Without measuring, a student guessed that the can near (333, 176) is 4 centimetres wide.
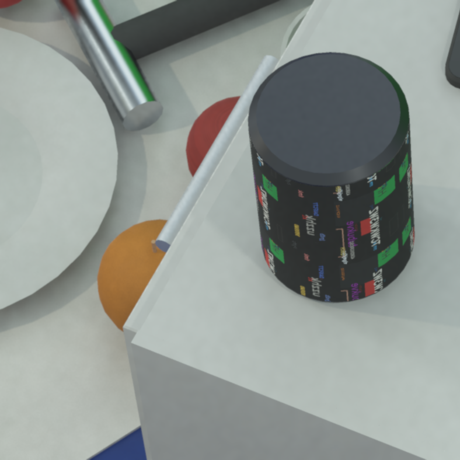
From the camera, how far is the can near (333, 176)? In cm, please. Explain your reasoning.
Actual size ≈ 7.3 cm
Endpoints: (254, 184), (411, 170)
Size in the image = √((411 - 254)² + (184 - 170)²) = 158 px
Focal length ≈ 3490 px
Distance = focal length · actual size / size in the image = 3490 · 7.3 / 158 = 161.2 cm
